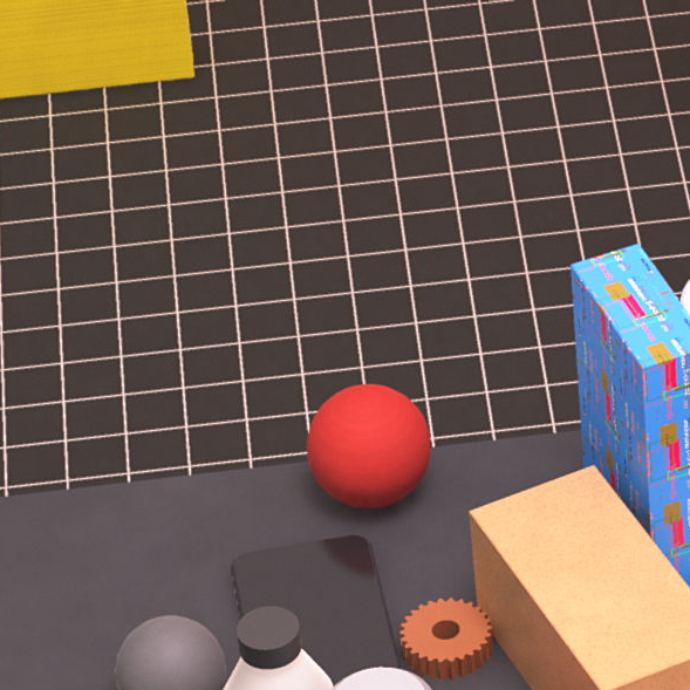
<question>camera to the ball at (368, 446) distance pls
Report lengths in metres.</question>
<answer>2.33 m from the camera.</answer>
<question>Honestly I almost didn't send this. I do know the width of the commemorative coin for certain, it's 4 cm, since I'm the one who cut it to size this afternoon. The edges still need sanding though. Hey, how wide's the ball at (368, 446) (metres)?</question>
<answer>I'd put it at 0.07 m.</answer>
